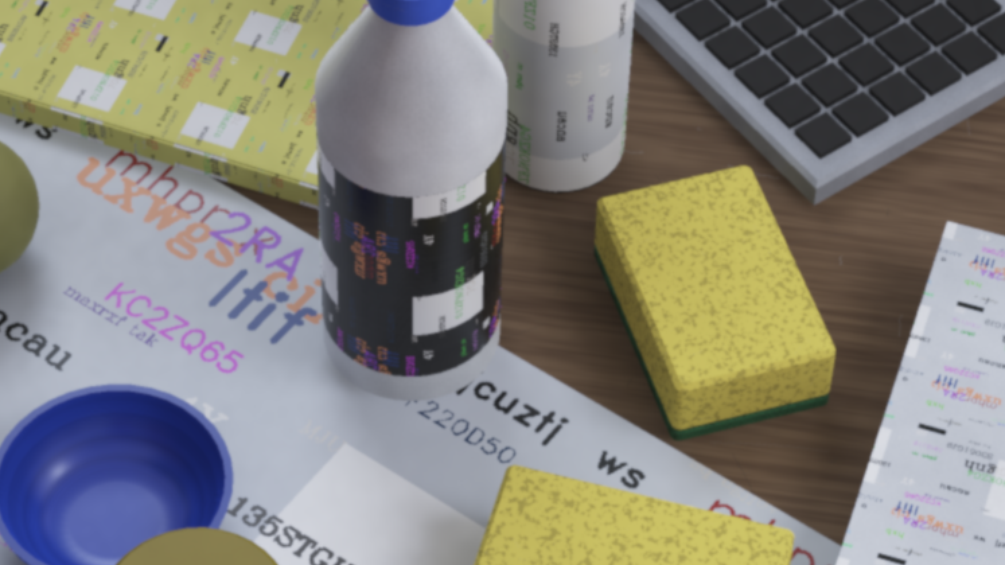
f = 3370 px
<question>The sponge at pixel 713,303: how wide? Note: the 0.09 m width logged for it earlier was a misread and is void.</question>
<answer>About 0.07 m.</answer>
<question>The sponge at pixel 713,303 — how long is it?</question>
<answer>About 0.1 m.</answer>
